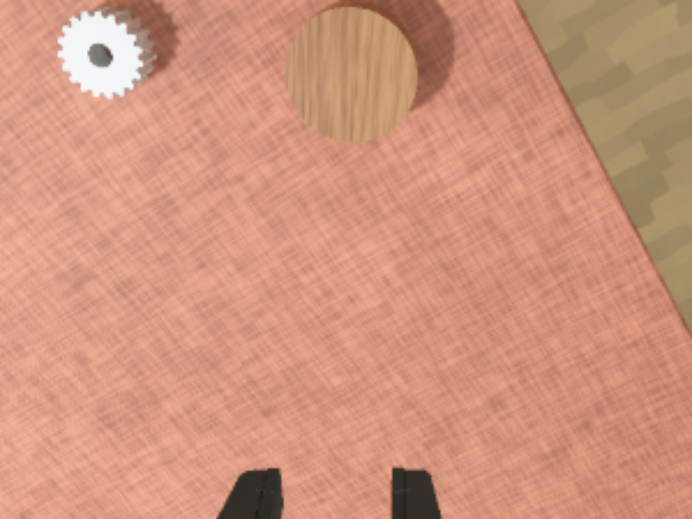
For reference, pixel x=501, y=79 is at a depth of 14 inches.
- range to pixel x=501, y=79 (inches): 14
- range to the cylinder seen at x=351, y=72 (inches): 13
